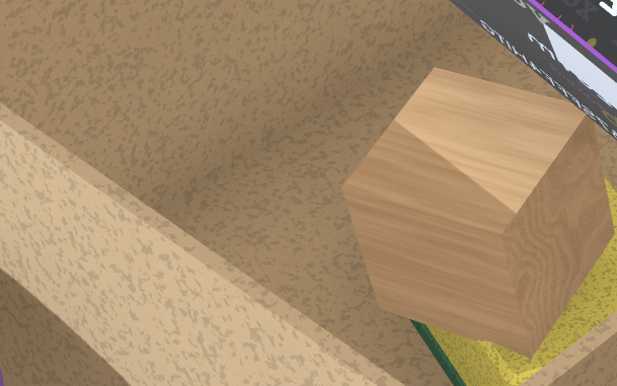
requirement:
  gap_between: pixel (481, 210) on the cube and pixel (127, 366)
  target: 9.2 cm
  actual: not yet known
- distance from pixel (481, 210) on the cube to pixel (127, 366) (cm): 9.6
